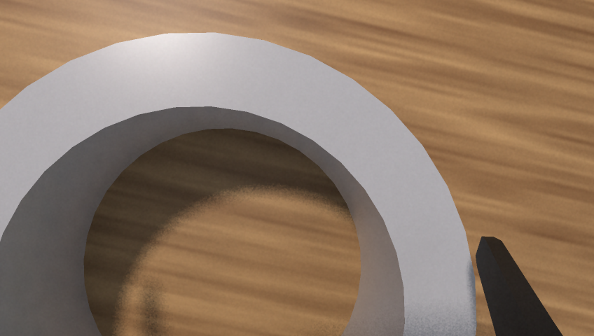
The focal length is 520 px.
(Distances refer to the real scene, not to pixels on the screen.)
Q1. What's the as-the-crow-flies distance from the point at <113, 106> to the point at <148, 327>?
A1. 7.3 centimetres.

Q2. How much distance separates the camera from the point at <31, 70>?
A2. 14 centimetres.

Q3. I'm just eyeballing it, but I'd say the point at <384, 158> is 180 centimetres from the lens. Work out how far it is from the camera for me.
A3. 9.6 centimetres.

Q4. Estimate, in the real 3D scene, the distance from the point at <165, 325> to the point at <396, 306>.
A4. 7 centimetres.

